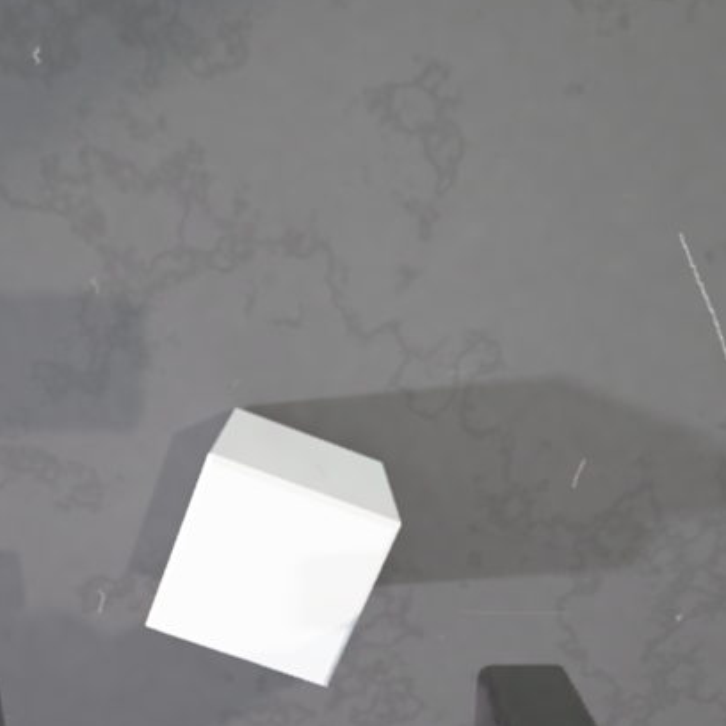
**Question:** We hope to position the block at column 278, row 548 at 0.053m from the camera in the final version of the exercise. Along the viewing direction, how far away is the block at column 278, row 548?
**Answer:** 0.104m

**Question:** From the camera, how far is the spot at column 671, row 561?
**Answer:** 0.15m

